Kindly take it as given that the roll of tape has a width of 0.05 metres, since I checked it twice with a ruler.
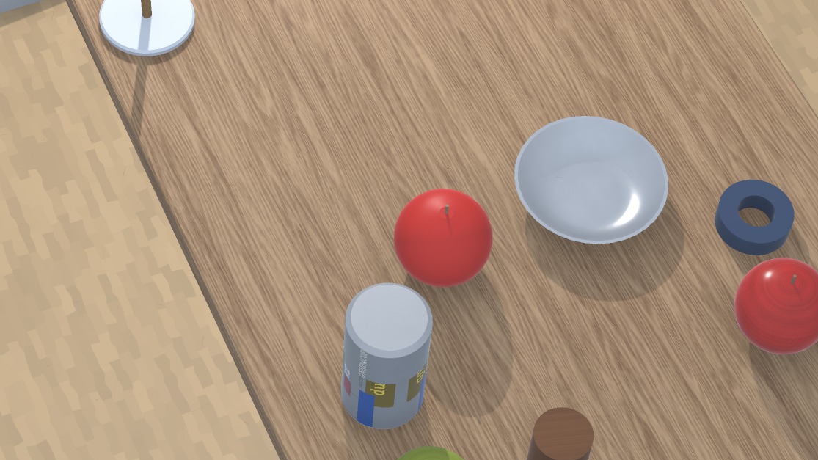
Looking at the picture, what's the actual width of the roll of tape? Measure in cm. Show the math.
Physical size ≈ 5.0 cm (given)
No estimate is needed, so the answer is 5.0 cm.
